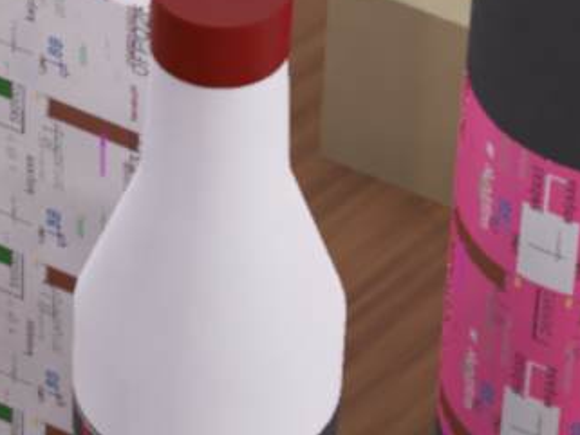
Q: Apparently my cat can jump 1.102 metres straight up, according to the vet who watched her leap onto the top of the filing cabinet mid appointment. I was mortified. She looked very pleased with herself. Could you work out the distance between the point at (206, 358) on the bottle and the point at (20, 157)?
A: 0.105 metres.
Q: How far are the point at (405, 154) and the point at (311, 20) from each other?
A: 0.075 metres.
